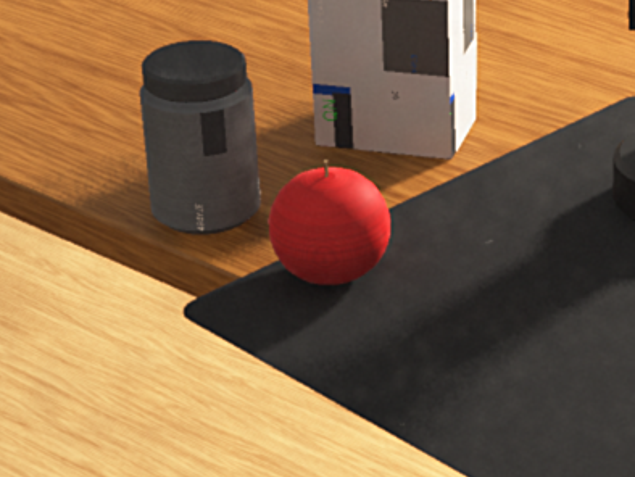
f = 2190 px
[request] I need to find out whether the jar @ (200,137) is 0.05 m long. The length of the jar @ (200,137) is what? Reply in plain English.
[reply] I make the jar @ (200,137) about 0.12 m.
